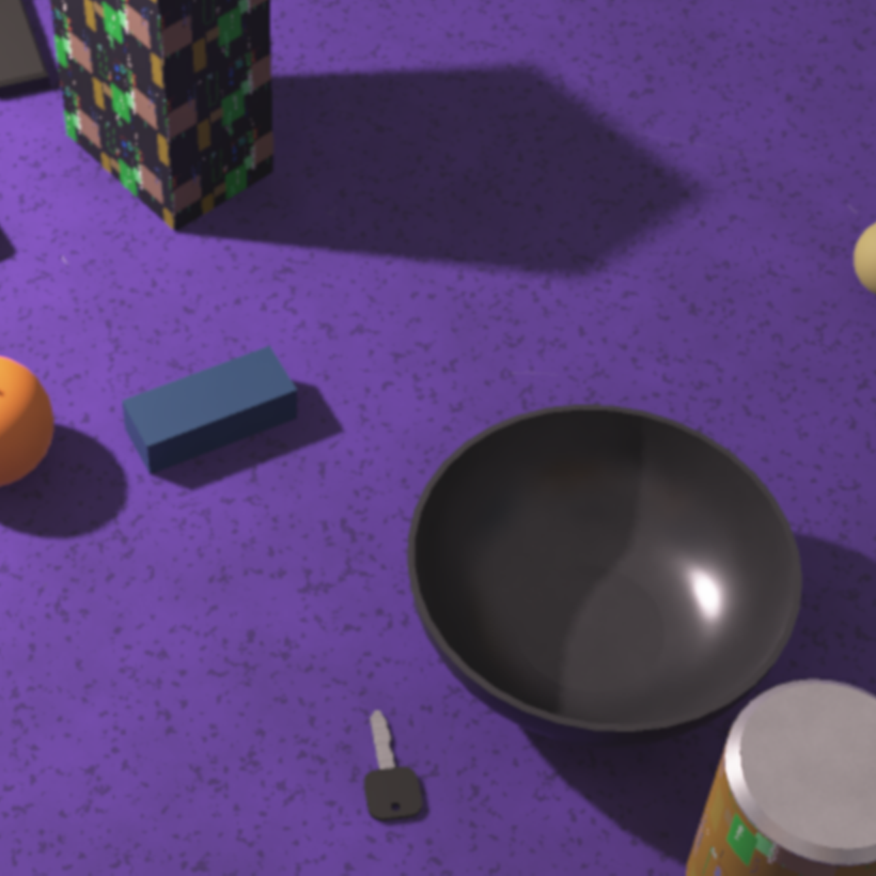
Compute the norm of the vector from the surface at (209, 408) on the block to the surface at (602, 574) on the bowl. ~19.3 cm.
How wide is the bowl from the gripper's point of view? ~16 cm.
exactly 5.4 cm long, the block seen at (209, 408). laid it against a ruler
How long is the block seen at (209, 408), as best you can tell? 5.4 cm.
